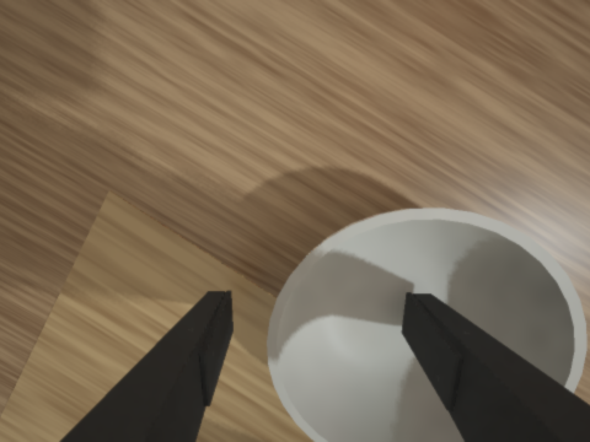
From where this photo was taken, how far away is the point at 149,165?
11 centimeters
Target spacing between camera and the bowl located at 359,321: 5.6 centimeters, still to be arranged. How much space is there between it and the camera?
11.3 centimeters
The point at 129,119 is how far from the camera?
10.7 centimeters
